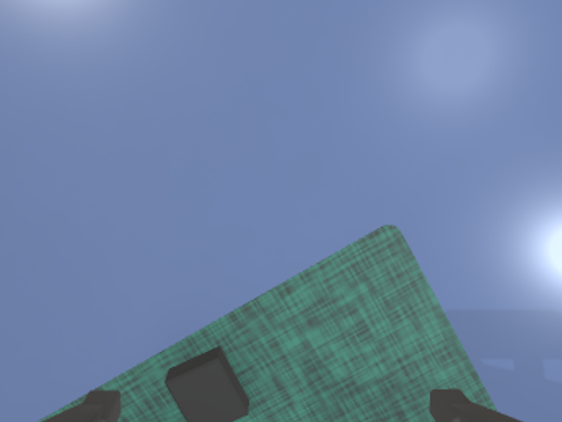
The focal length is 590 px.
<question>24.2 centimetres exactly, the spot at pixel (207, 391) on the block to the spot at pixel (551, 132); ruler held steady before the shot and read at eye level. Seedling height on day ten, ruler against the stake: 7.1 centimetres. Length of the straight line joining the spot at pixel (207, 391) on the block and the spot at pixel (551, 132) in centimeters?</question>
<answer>24.2</answer>
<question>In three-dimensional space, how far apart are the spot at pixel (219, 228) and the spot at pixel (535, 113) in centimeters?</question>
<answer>18.6</answer>
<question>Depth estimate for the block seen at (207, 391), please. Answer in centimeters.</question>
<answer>33.4</answer>
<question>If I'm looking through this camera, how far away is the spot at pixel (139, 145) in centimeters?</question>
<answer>33.4</answer>
